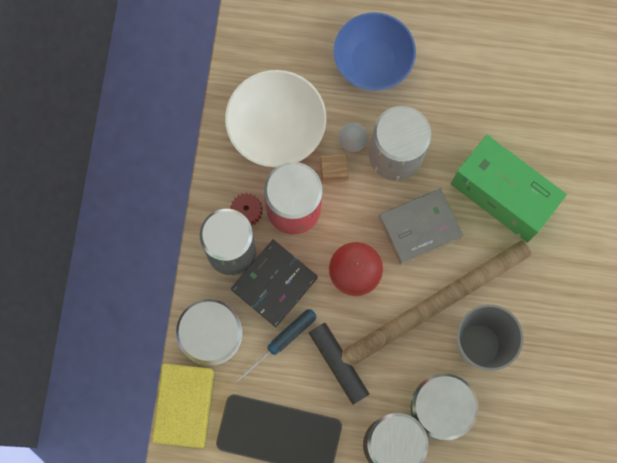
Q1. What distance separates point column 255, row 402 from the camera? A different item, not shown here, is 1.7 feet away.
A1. 4.9 feet.

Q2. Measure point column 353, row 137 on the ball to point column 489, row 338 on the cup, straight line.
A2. 1.1 feet.

